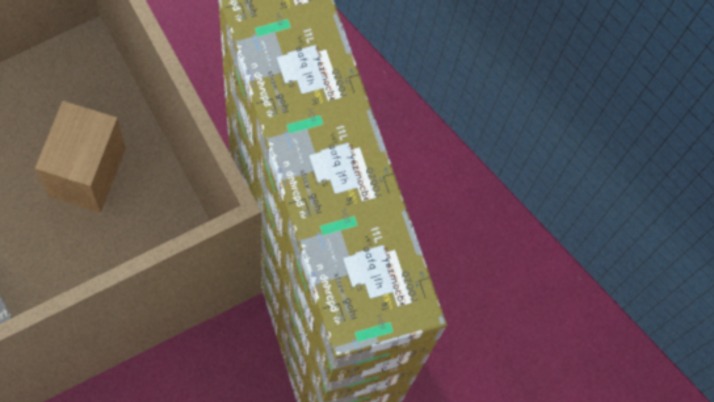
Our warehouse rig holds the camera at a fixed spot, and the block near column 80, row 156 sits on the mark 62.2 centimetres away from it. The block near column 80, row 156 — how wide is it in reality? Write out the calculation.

Distance = 62.2 cm (as stated)
Edge pixels: (46, 142), (116, 169)
Size in pixels = √((116 − 46)² + (169 − 142)²) = 75 px
Focal length ≈ 1200 px
Physical size = distance × size in pixels / focal length = 62.2 × 75 / 1200 = 3.9 cm
